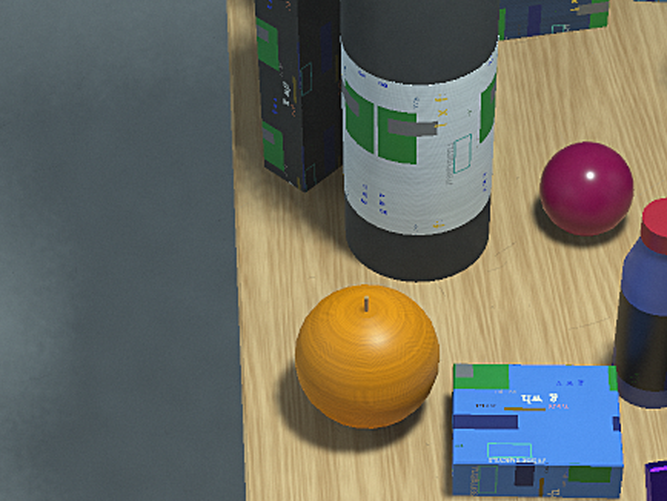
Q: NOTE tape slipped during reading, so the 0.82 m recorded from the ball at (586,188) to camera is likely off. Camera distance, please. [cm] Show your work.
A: Physical size ≈ 5.5 cm
Edges: (553, 221), (619, 155)
Apparent size = √((619 − 553)² + (221 − 155)²) = 93 px
Focal length ≈ 2100 px
Distance = focal length × physical size / apparent size = 2100 × 5.5 / 93 = 124.2 cm
